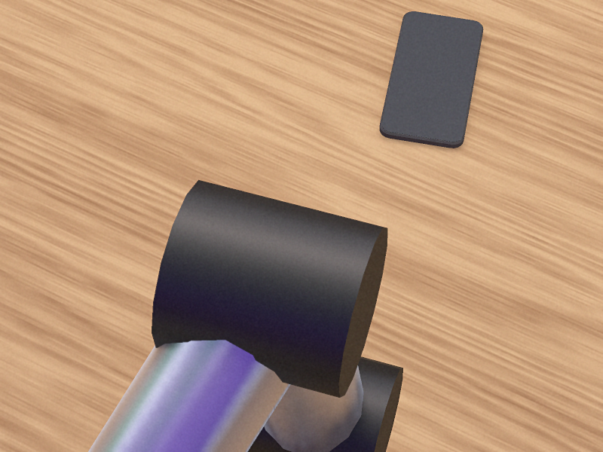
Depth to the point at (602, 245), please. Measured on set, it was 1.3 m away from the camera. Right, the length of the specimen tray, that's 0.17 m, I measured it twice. 1.3 m.
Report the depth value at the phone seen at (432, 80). Approx. 1.39 m.
